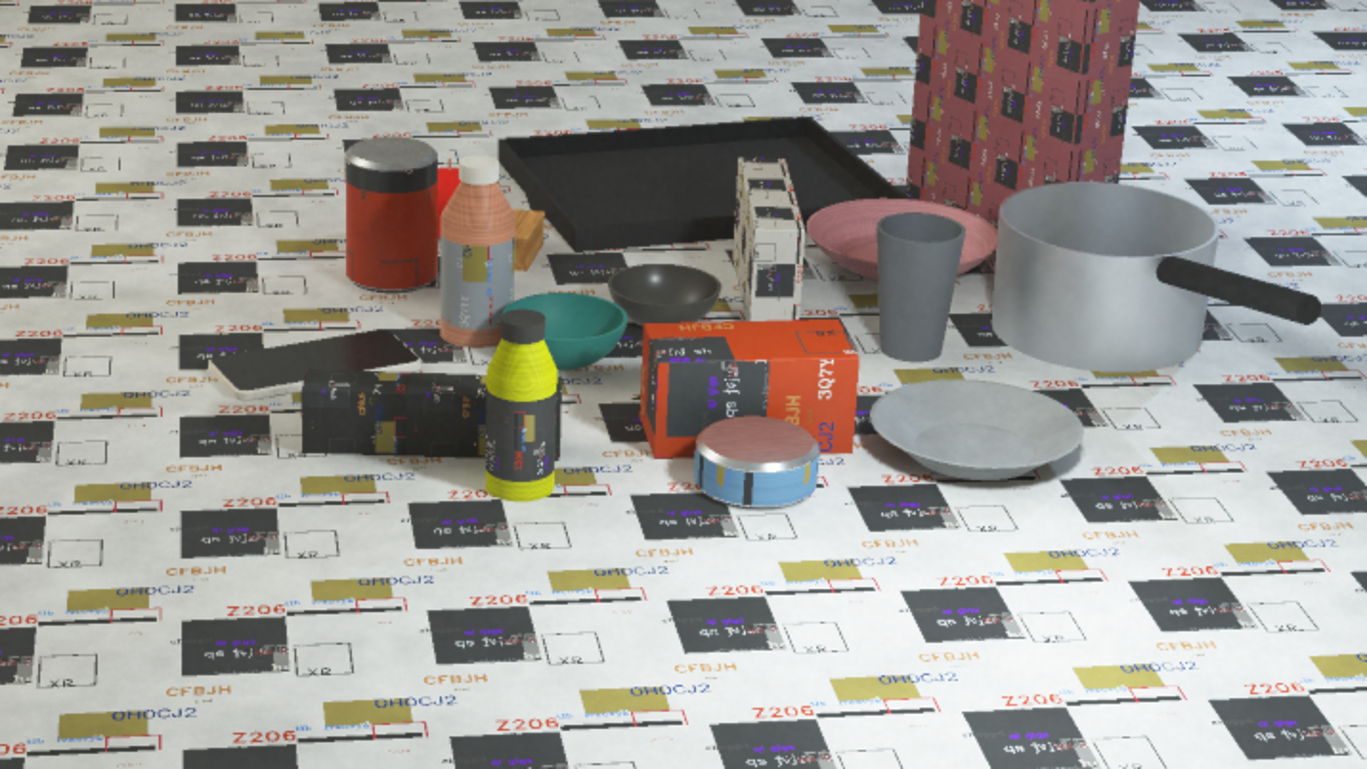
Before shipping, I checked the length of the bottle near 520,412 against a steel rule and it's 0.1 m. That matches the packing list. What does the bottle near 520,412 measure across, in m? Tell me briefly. 0.04 m wide.
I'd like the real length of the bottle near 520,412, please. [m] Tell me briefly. 0.1 m end to end.
